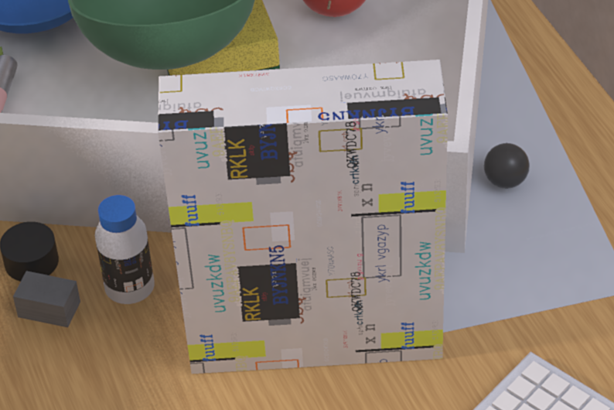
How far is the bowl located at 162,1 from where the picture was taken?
1.68 meters

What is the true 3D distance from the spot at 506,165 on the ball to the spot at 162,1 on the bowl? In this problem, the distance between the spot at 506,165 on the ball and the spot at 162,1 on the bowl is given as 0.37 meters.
0.37 meters

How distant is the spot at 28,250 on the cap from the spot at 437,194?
0.39 meters

